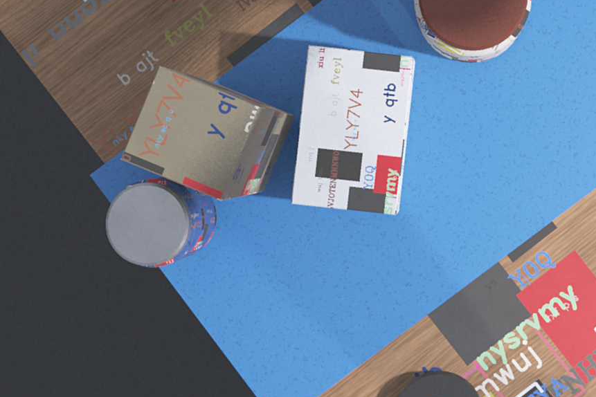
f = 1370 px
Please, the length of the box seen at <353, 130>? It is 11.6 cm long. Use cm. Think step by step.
Real span = 11.6 cm (given)
No estimate is needed, so the answer is 11.6 cm.
